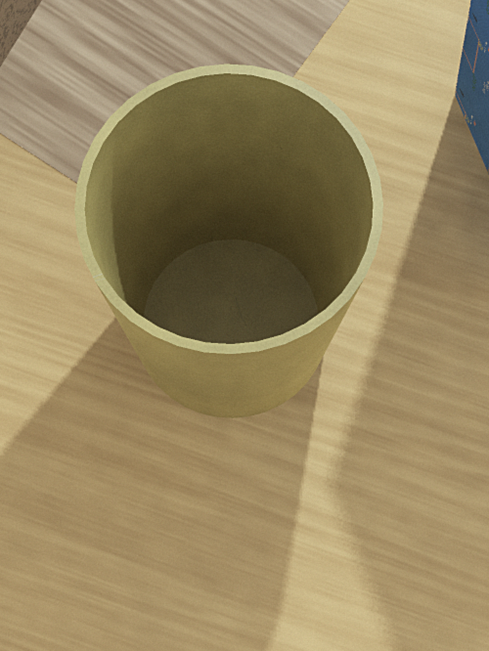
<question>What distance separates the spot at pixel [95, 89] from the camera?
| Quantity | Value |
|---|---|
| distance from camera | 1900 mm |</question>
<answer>Using the given value, 1900 mm.</answer>
